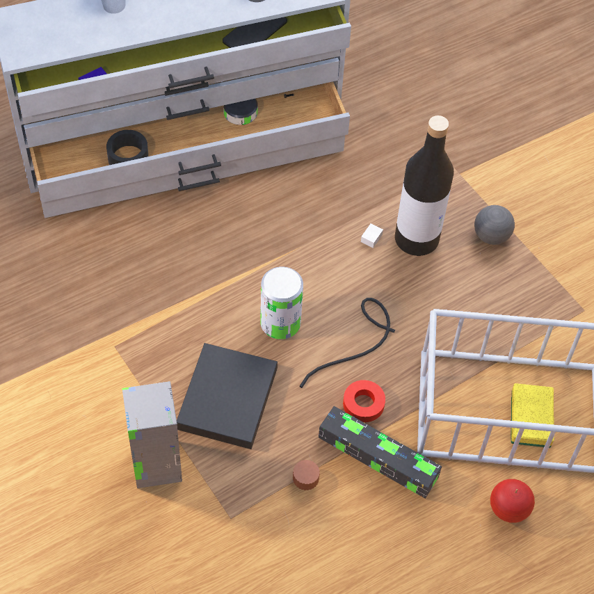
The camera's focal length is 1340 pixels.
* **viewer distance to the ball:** 2.22 metres
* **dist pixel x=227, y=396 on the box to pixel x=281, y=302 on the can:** 0.17 metres
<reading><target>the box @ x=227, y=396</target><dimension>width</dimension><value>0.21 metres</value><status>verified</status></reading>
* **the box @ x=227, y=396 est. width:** 0.21 metres
